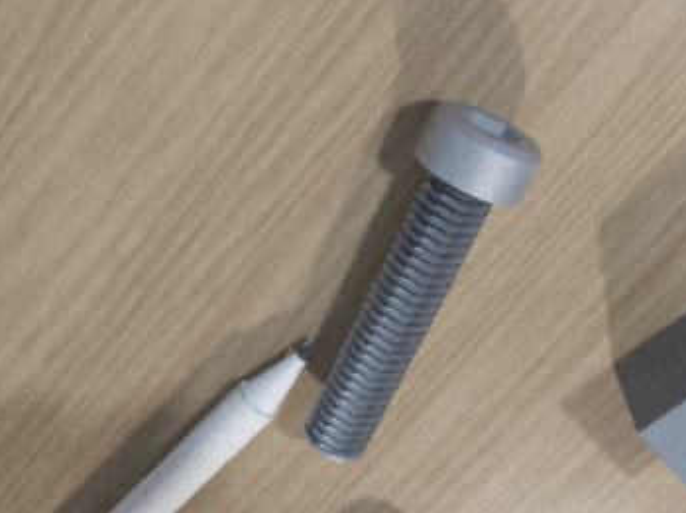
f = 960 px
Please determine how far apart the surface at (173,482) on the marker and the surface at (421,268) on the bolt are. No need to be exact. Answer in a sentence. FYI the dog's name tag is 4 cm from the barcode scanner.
They're about 11 cm apart.
